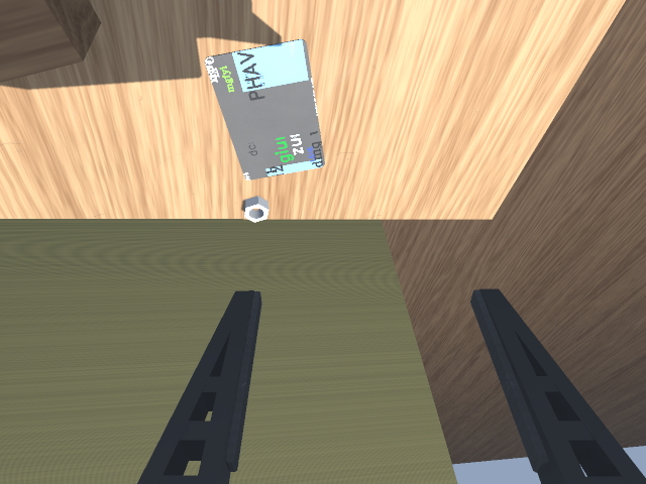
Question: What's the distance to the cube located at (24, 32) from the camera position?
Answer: 17 cm

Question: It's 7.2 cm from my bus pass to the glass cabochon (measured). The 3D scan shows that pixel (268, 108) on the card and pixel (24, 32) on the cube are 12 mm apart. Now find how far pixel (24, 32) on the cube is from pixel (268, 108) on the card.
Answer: That 12 mm doesn't fit this picture. I'd estimate 11.9 cm.

